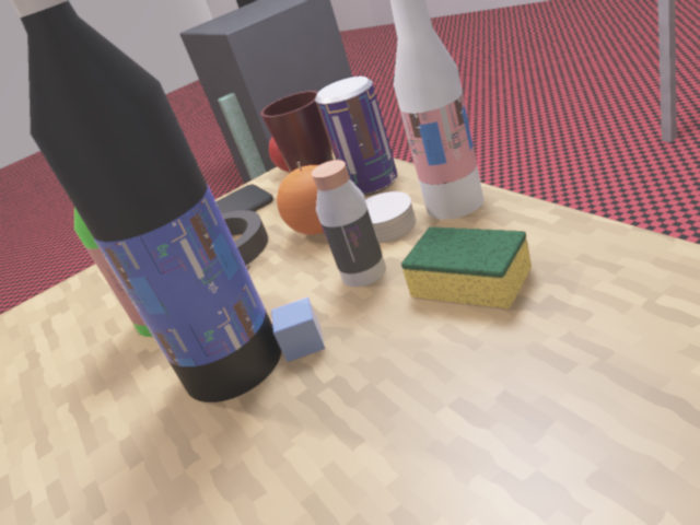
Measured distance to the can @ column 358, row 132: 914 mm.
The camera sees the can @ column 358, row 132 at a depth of 914 mm.
